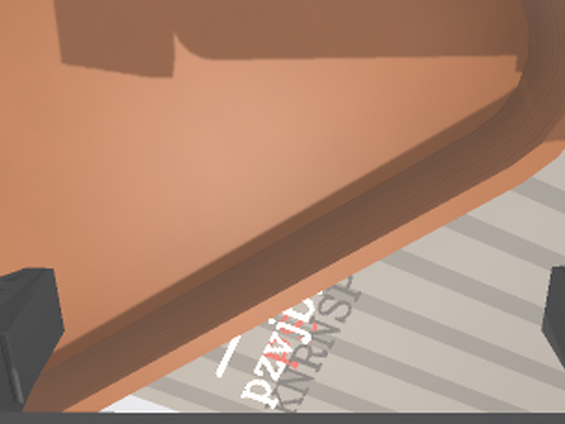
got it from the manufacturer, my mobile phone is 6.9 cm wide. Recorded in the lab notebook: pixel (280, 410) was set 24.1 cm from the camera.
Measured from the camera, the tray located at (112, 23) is 18.2 cm away.
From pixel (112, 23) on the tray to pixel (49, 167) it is 5.3 cm.
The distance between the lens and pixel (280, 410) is 24.1 cm.
